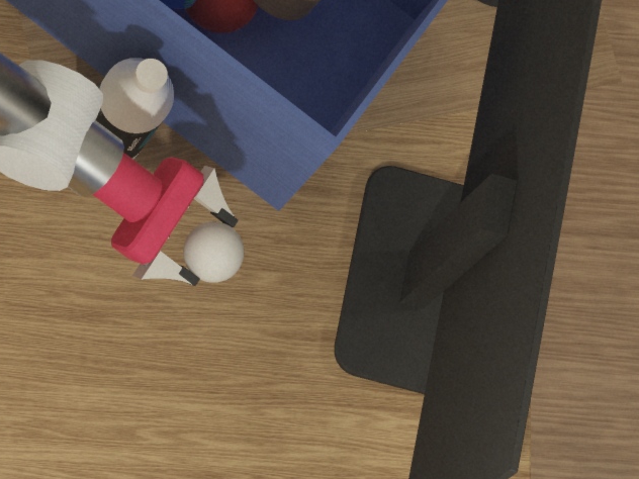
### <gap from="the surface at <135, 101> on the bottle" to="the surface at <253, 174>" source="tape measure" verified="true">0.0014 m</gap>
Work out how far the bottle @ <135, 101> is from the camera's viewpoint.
3.62 m

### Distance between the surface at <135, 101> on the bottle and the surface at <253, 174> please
About 0.19 m, going by the photo. Is 0.0014 m a typo?

